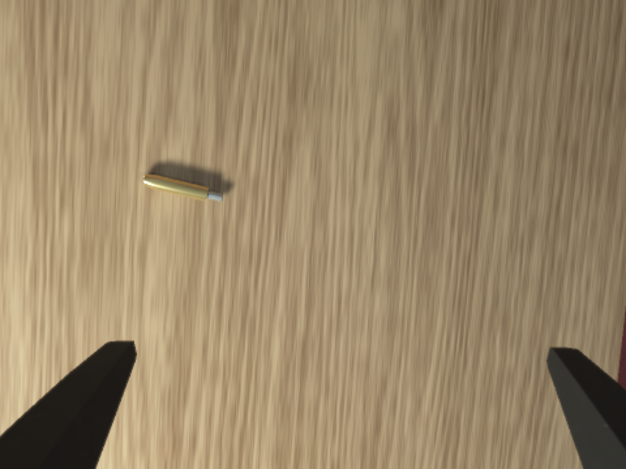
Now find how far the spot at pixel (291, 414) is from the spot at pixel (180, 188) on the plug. 7.4 in.
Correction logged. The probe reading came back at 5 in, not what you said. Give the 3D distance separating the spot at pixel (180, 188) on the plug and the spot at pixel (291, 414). 5 in.
